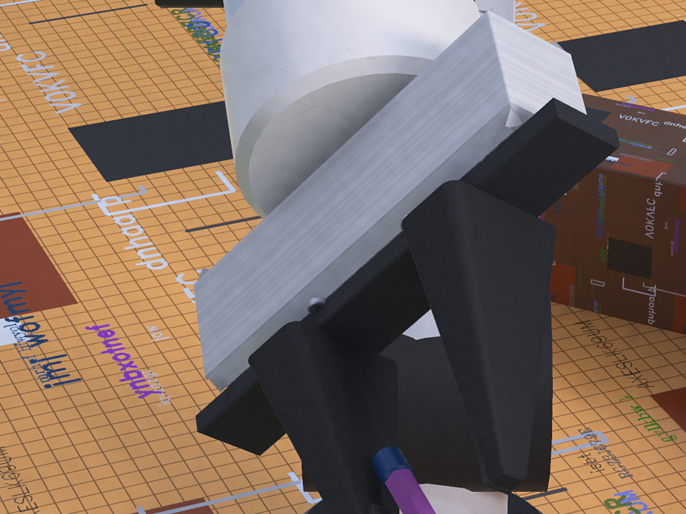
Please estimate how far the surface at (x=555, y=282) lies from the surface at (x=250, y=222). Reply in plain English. Around 6.4 in, point to point.
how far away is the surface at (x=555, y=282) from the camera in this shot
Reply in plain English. Roughly 47 in.
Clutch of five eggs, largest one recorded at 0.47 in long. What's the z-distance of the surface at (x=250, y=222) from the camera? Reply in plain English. Roughly 50.1 in.
